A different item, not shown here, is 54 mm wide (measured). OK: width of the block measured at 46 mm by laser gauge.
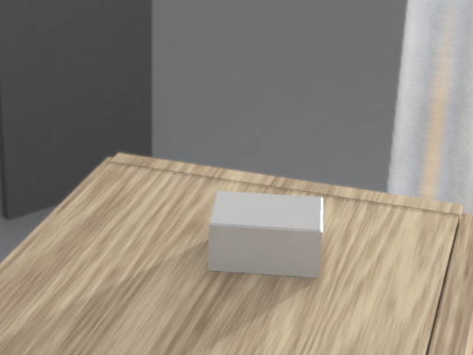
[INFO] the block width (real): 46 mm
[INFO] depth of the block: 449 mm
